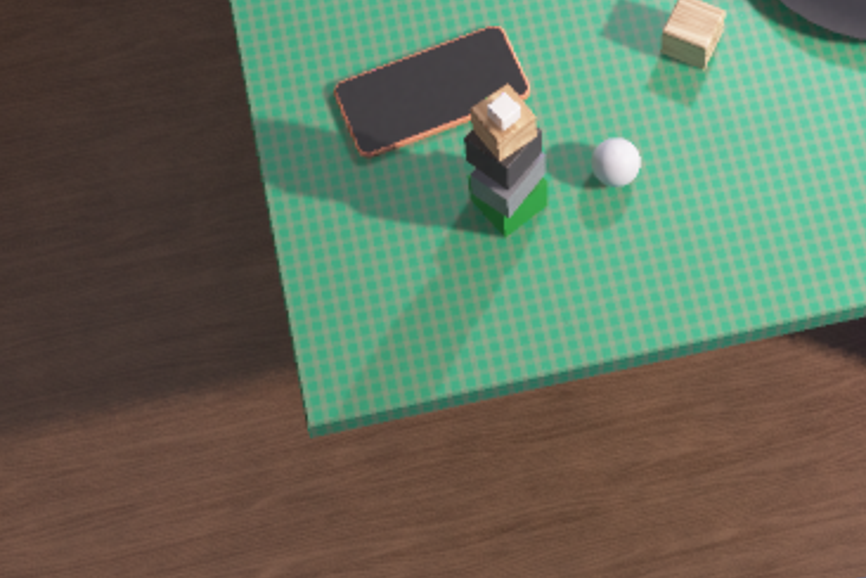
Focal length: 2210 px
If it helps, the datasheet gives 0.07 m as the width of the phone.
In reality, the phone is 0.07 m wide.
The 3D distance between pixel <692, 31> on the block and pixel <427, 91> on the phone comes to 0.21 m.
